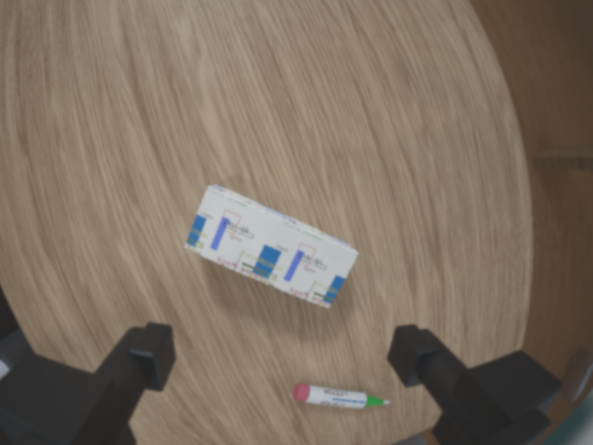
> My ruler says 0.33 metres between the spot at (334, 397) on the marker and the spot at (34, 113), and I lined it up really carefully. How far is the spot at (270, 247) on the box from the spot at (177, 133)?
~0.089 metres
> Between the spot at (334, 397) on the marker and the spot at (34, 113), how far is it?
0.33 metres
